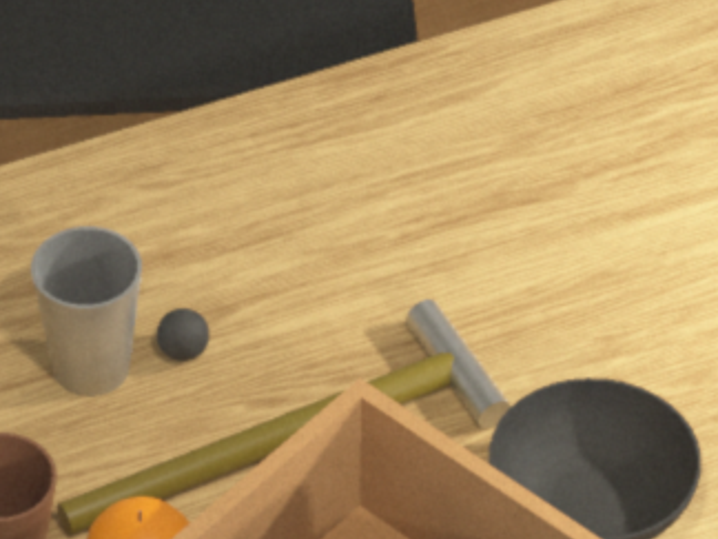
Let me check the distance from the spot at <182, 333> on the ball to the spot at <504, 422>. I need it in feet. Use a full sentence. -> The spot at <182, 333> on the ball and the spot at <504, 422> are 0.8 feet apart.
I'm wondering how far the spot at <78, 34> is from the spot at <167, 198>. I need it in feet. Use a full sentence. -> From the spot at <167, 198> to the spot at <78, 34> it is 2.4 feet.
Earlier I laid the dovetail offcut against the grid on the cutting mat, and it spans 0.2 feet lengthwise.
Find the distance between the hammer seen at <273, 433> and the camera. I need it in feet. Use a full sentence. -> Measured from the camera, the hammer seen at <273, 433> is 11.2 feet away.
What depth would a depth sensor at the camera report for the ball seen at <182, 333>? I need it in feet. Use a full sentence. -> The ball seen at <182, 333> is at a depth of 11.4 feet.
